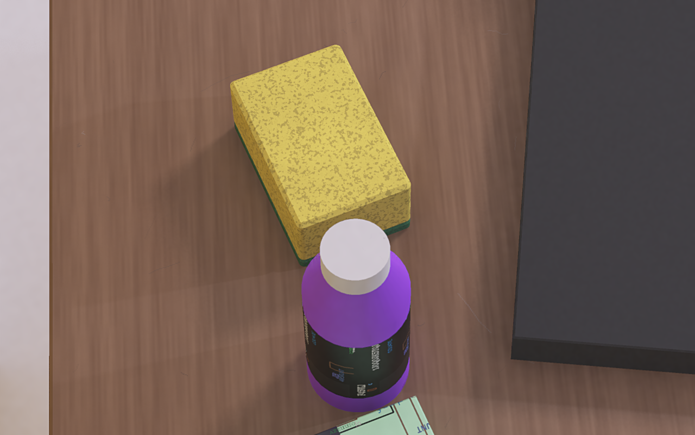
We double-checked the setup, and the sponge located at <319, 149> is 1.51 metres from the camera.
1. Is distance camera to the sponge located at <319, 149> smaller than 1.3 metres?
no
